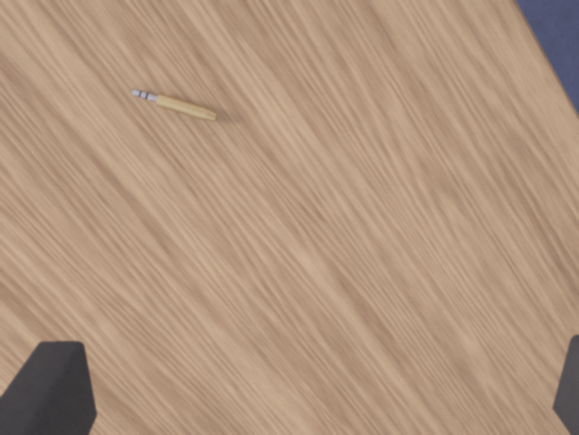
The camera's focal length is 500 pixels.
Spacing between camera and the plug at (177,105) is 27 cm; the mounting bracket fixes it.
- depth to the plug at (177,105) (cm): 27
